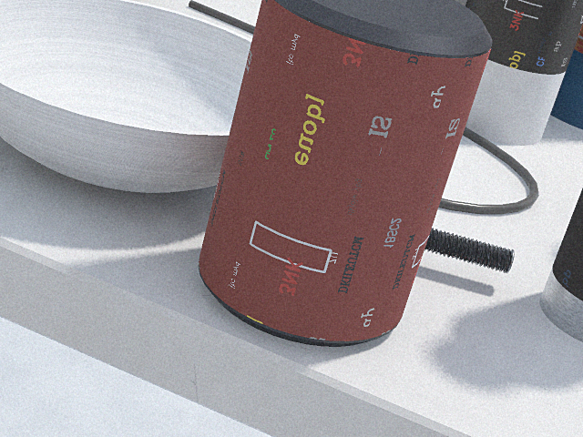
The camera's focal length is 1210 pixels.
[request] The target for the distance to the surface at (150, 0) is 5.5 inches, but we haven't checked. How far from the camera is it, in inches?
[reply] 27.5
